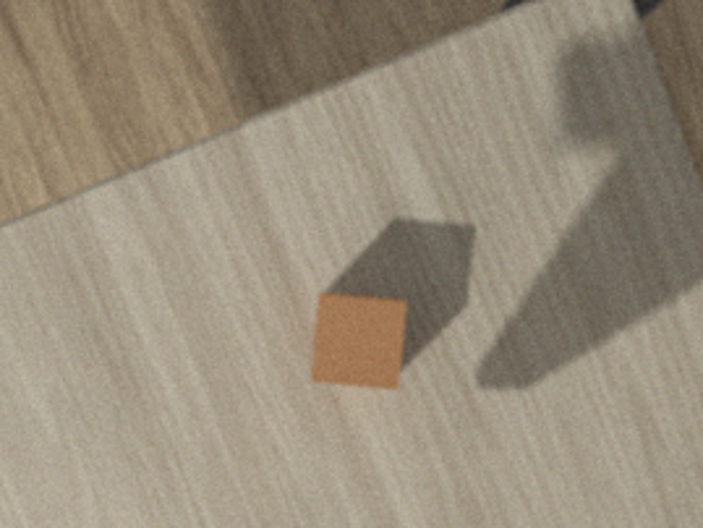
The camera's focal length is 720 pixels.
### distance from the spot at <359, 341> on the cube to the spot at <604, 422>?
8 cm.

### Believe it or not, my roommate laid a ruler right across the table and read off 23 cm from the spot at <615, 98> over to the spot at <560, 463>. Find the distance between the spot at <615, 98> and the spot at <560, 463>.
23 cm.

